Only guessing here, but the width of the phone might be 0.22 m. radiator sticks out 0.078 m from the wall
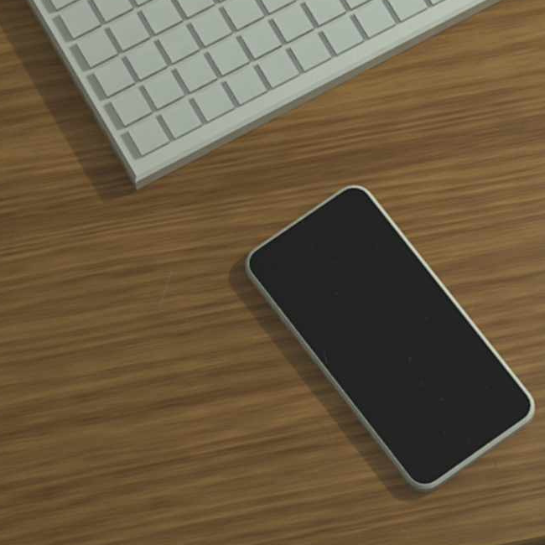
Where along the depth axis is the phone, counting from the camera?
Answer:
I'd say 2.09 m.
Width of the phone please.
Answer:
That'd be about 0.08 m.
